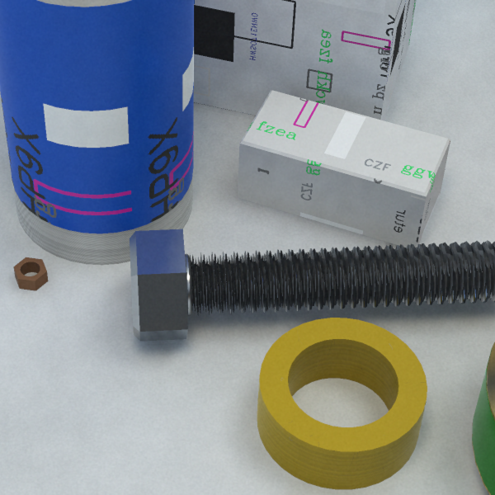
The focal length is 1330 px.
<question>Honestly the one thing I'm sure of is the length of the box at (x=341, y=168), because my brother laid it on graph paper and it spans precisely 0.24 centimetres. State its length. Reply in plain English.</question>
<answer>Roughly 6.9 centimetres. The 0.24 centimetres figure must have the wrong number or unit.</answer>
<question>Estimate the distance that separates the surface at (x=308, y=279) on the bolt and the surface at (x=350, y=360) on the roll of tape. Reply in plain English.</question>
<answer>Around 2.8 centimetres, point to point.</answer>
